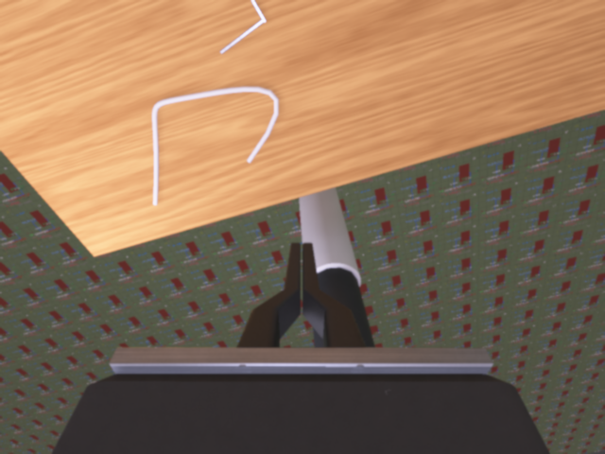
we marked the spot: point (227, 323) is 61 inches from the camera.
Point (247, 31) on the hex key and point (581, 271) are 70.8 inches apart.
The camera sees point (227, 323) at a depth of 61 inches.
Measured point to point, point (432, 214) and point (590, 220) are 25.7 inches apart.
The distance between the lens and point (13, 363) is 64.7 inches.
